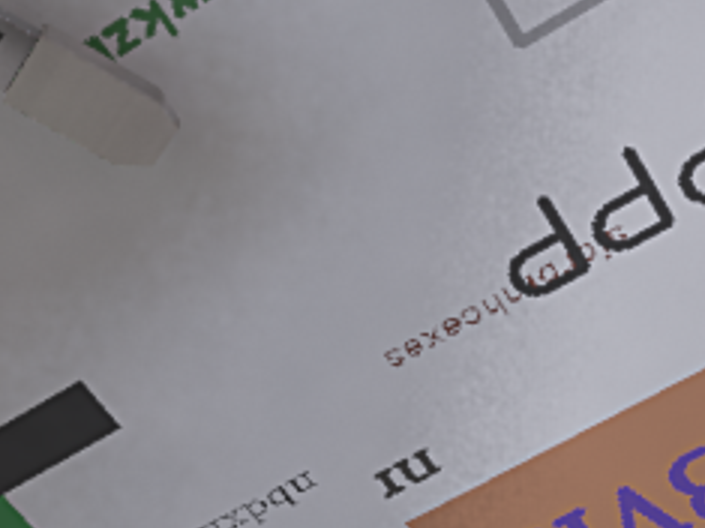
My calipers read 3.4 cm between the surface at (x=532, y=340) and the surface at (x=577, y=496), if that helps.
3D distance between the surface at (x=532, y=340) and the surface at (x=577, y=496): 3.4 cm
